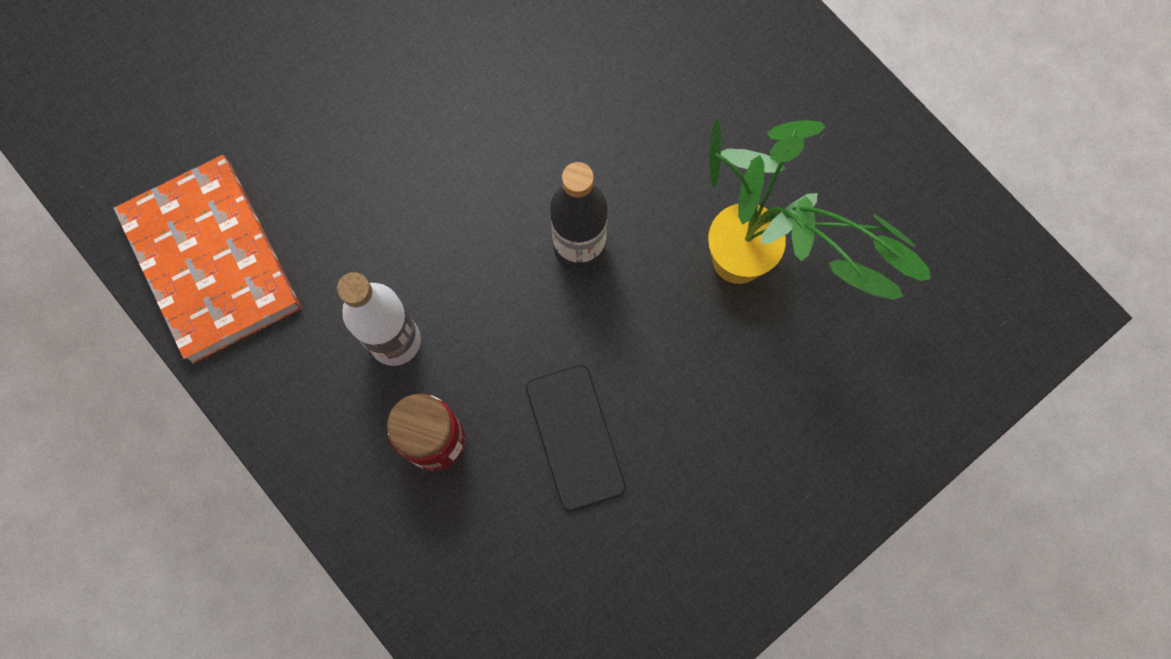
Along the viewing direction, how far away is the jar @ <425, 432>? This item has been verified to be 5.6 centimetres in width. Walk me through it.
Real span = 5.6 cm (from the question)
Edge pixels: (402, 455), (449, 409)
Apparent span = √((449 − 402)² + (455 − 409)²) = 66 px
Focal length ≈ 1130 px
Depth = focal length × real span ÷ apparent span = 1130 × 5.6 ÷ 66 = 95.9 cm
